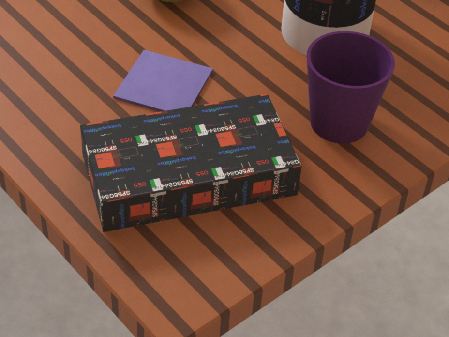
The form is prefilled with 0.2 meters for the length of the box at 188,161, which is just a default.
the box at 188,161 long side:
0.17 meters
